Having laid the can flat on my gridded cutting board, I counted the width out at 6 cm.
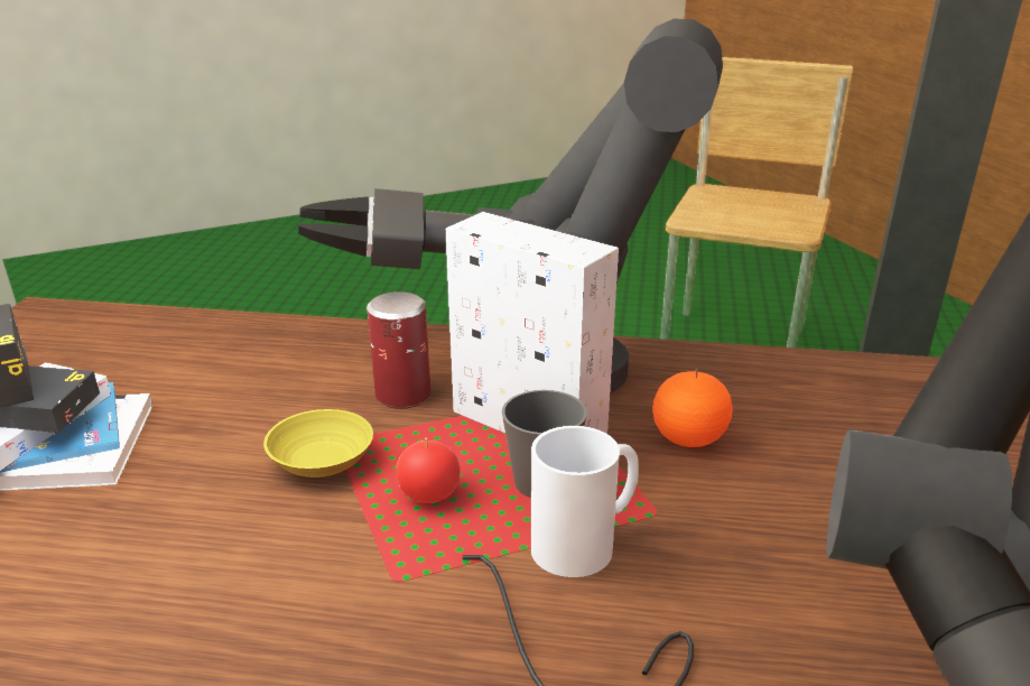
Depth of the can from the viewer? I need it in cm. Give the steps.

Actual size ~ 6.0 cm, as given
Edges: (371, 353), (428, 348)
Apparent size = sqrt((428 - 371)**2 + (353 - 348)**2) = 57 px
Focal length ~ 940 px
Distance from the camera = focal length * actual size / apparent size = 940 * 6.0 / 57 = 98.9 cm
